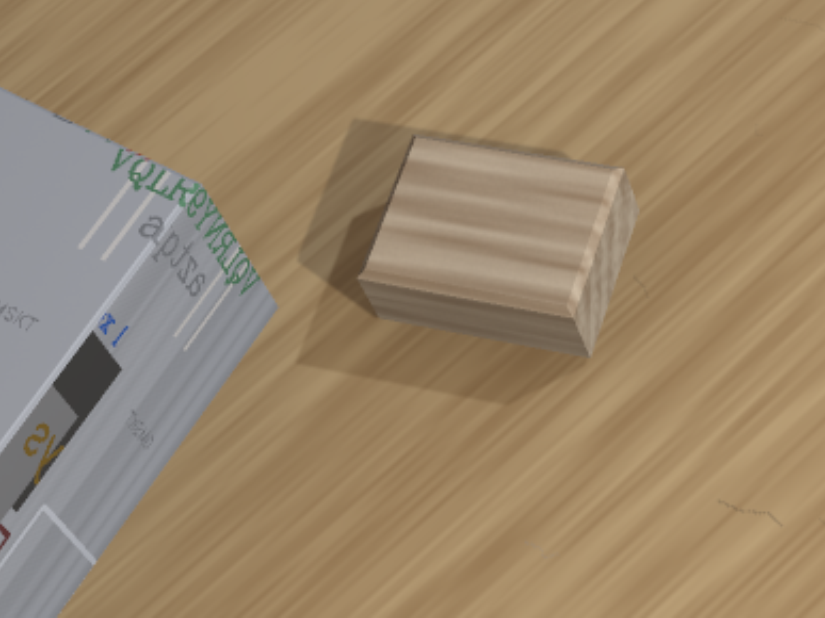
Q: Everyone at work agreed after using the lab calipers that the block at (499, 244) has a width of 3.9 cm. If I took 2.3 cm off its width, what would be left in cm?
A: That comes to 1.6 cm.
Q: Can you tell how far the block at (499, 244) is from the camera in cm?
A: It's 40.2 cm away.
